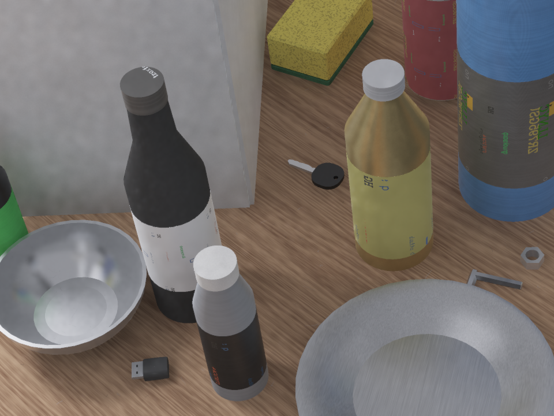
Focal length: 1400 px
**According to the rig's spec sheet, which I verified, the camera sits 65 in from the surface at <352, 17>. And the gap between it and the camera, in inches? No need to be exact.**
65 in

